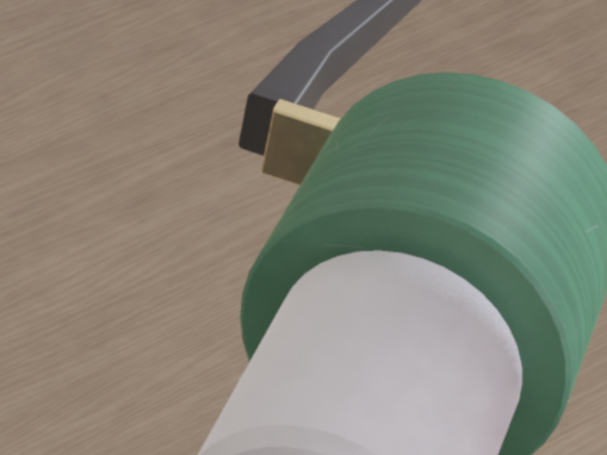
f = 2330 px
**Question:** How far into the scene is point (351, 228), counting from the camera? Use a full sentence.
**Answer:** The distance between the lens and point (351, 228) is 511mm.

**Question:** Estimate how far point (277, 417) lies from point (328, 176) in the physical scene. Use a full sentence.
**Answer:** In the real scene, point (328, 176) and point (277, 417) are separated by 84mm, point to point.

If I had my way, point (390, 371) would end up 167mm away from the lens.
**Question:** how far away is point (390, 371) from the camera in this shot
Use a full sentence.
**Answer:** The distance from the camera to point (390, 371) is 474mm.

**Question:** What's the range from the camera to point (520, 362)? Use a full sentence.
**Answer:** Measured from the camera, point (520, 362) is 512mm away.

